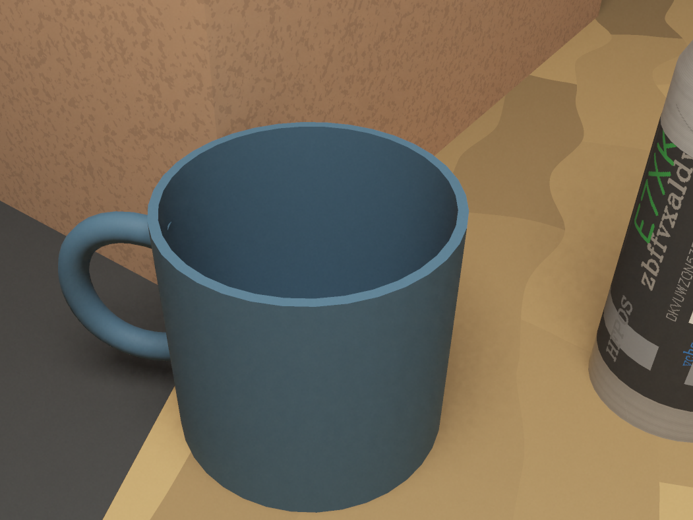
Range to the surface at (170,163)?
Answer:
The camera sees the surface at (170,163) at a depth of 28.2 centimeters.
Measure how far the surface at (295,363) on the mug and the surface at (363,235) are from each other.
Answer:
Taking depth into account, the surface at (295,363) on the mug and the surface at (363,235) are 8.9 centimeters apart.
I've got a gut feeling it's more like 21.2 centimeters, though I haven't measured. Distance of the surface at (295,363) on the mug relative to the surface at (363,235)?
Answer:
Going straight from the surface at (295,363) on the mug to the surface at (363,235) covers 8.9 centimeters.
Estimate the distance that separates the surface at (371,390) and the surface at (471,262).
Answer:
As the crow flies, the surface at (371,390) to the surface at (471,262) is 14 centimeters.
